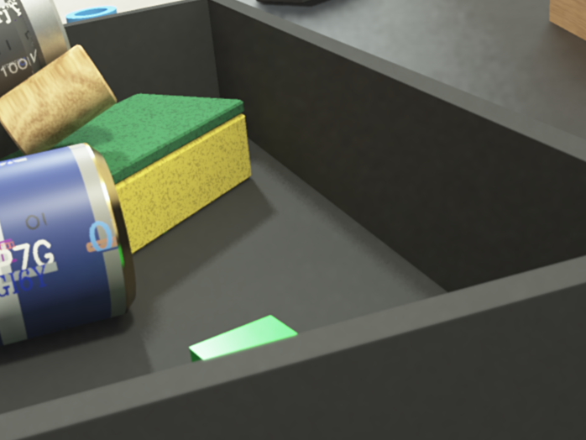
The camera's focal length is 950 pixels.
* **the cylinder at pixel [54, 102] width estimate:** 2.9cm
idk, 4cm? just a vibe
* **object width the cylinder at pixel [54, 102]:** 2.9cm
